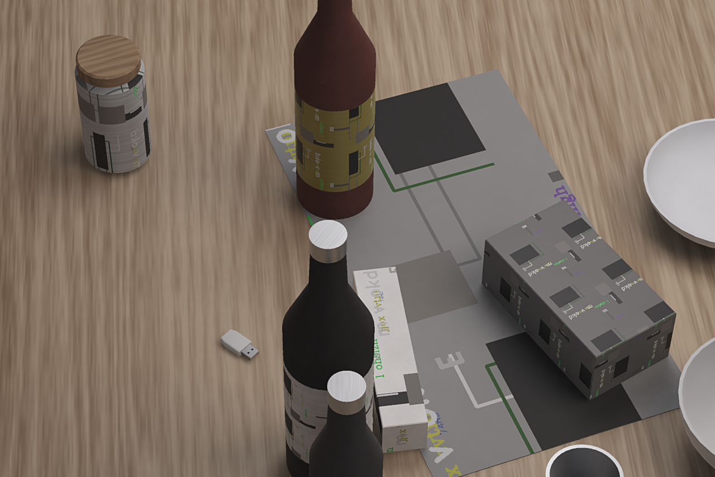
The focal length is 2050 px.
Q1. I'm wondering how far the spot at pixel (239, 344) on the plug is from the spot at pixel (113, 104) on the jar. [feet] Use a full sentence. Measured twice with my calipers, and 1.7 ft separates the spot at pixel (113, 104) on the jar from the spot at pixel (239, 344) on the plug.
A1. The distance from the spot at pixel (113, 104) on the jar to the spot at pixel (239, 344) on the plug is 1.7 ft.

